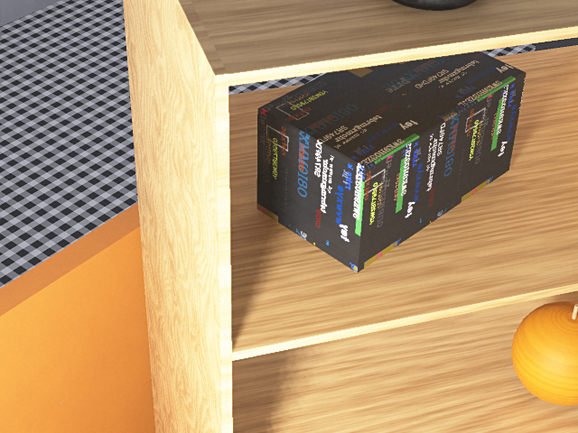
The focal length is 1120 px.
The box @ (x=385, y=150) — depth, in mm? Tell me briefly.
540 millimetres from the camera.
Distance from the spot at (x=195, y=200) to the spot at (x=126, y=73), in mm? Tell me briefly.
roughly 2182 millimetres
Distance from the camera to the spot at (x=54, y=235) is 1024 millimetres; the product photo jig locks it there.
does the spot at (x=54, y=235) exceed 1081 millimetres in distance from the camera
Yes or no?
no
